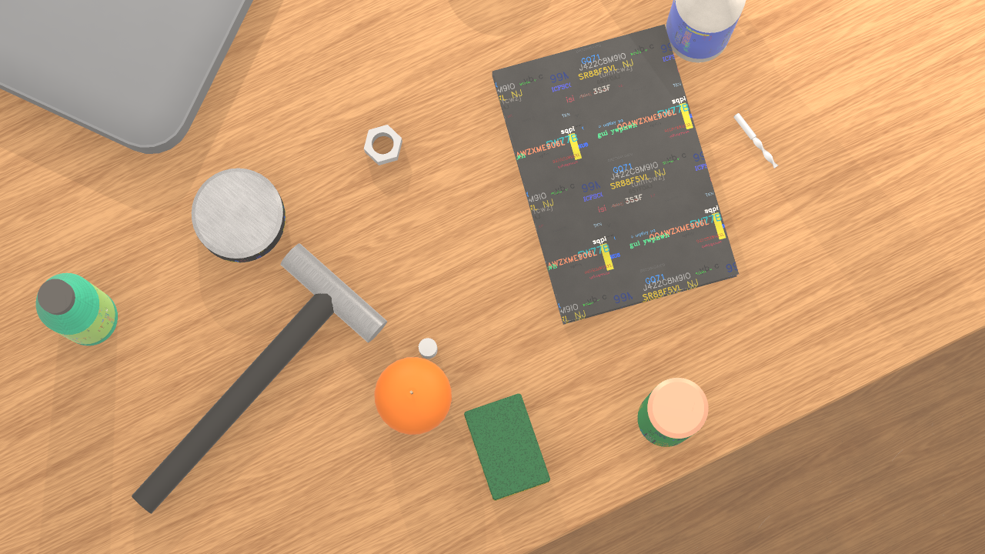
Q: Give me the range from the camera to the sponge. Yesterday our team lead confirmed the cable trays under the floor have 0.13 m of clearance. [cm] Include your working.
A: Physical span: about 5.6 cm
Opposite edges: (478, 456), (535, 437)
Span in pixels = sqrt((535 - 478)^2 + (456 - 437)^2) = 60 px
Focal length: about 2080 px
Distance from the camera = focal length * physical span / span in pixels = 2080 * 5.6 / 60 = 194.1 cm
